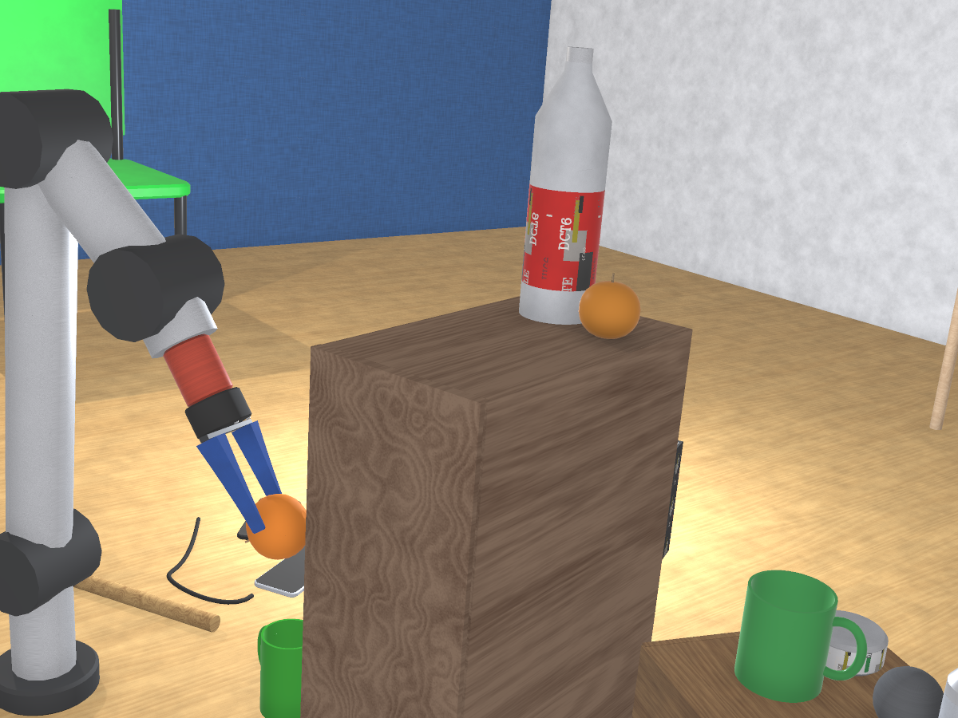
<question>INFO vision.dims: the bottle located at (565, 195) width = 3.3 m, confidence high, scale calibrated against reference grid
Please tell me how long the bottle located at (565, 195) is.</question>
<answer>12.3 in</answer>
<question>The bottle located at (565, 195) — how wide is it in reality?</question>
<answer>Roughly 3.3 in. The 3.3 m figure must have the wrong number or unit.</answer>
